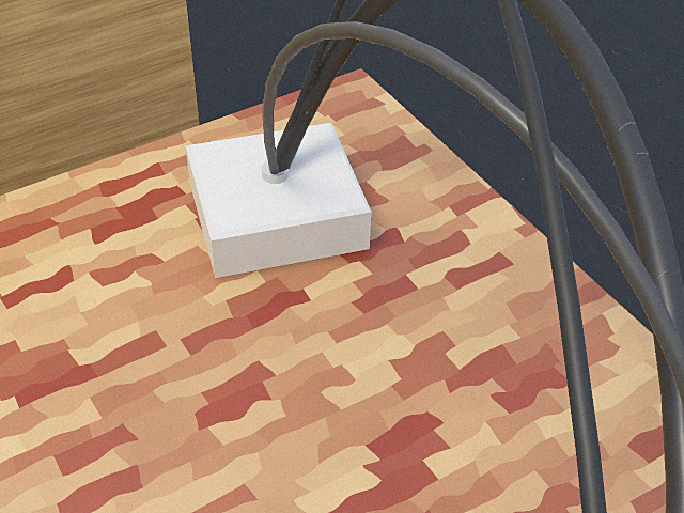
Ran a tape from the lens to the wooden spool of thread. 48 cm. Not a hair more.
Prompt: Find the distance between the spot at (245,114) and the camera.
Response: 58 cm

